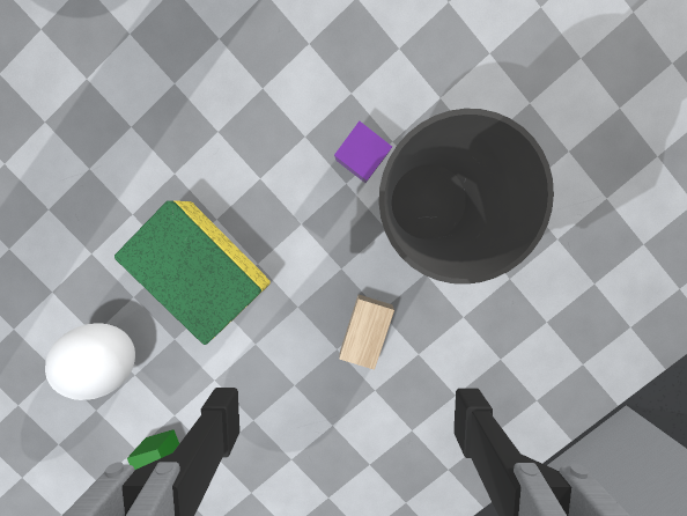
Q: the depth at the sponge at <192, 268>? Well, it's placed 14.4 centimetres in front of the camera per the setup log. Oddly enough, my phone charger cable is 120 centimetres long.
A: 14.4 centimetres.
